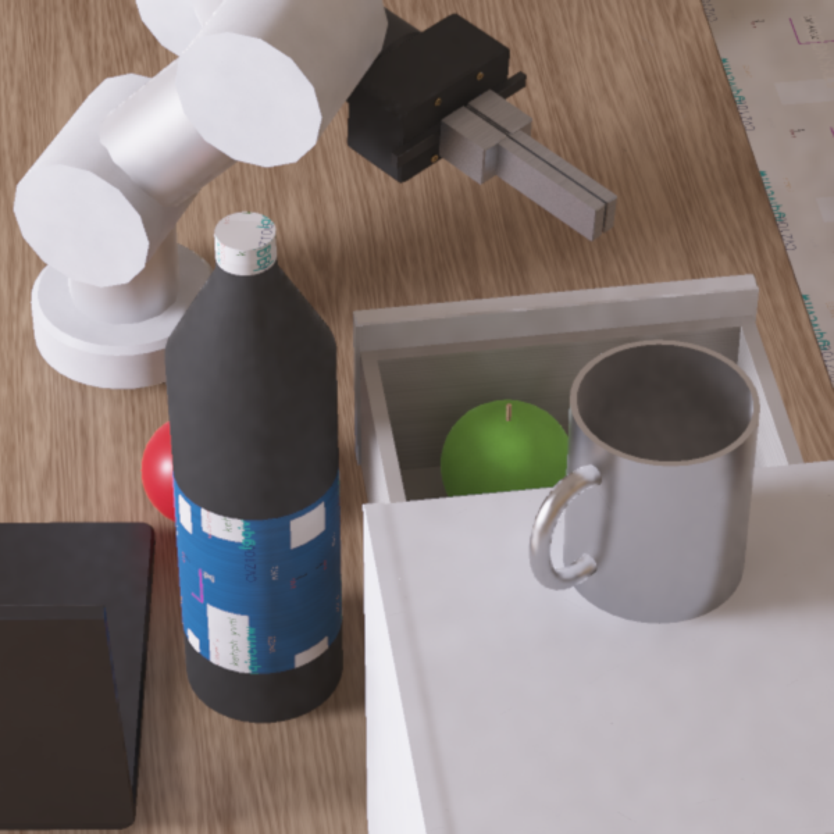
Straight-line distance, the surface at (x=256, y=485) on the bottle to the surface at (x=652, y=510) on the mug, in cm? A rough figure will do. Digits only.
27
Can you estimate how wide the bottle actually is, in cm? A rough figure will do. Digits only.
9
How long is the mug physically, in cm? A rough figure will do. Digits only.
13
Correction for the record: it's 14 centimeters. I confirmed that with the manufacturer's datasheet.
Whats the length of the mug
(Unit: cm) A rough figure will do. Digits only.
14
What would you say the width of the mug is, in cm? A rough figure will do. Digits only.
9
